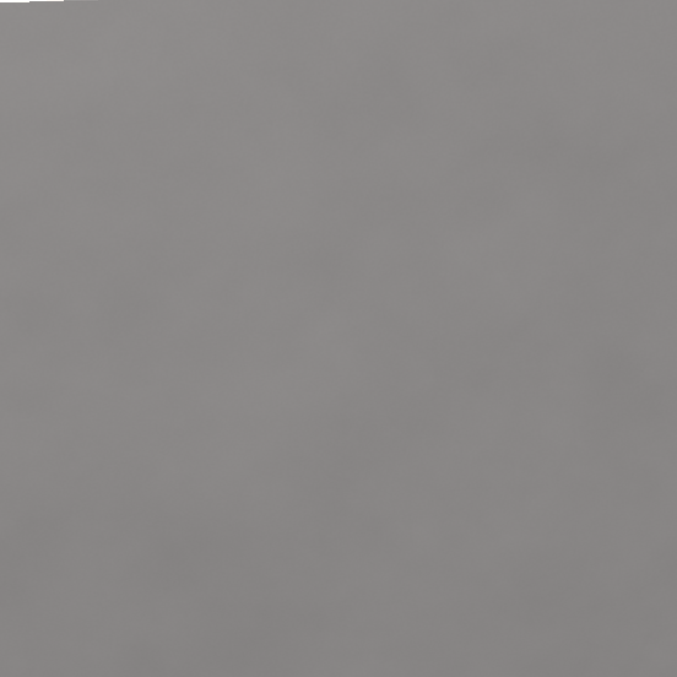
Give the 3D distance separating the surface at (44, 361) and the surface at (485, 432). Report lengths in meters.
0.139 meters
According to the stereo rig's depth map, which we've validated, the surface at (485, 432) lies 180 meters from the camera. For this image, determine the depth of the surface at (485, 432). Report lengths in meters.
That 180 meters doesn't fit this picture. I'd estimate 0.741 meters.
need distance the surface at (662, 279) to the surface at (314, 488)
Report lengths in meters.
0.126 meters
